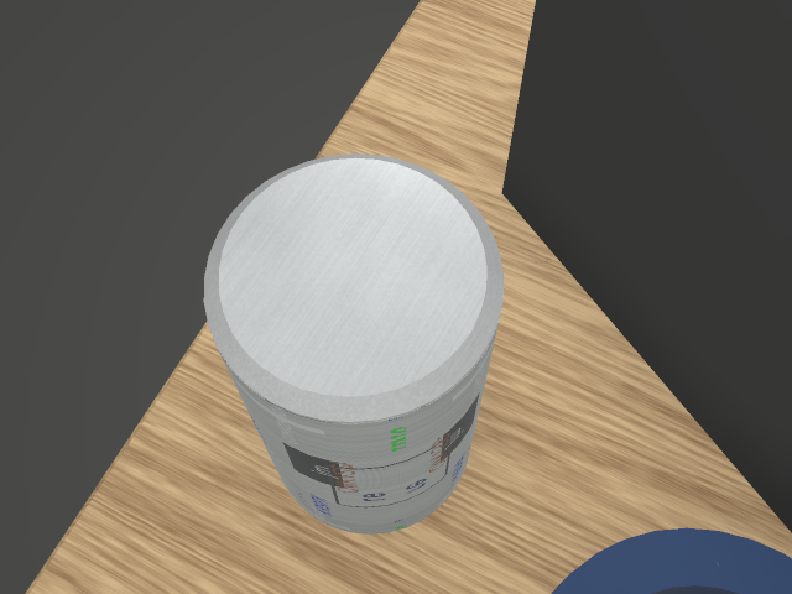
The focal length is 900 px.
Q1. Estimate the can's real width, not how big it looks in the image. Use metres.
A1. 0.063 m

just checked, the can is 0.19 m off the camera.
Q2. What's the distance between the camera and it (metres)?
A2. 0.19 m

